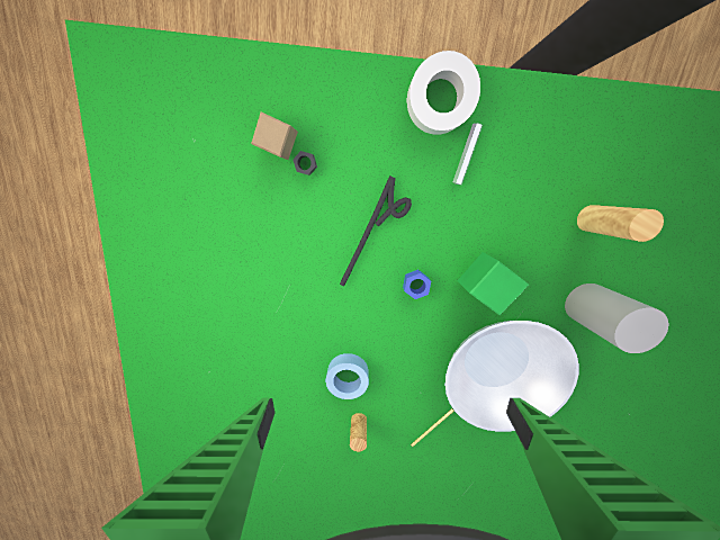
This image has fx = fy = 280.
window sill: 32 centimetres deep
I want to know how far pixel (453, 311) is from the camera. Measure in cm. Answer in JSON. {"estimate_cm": 31.2}
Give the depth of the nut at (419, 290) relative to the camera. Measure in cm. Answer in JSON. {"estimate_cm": 30}
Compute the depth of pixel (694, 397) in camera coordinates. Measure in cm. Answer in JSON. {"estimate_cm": 33.7}
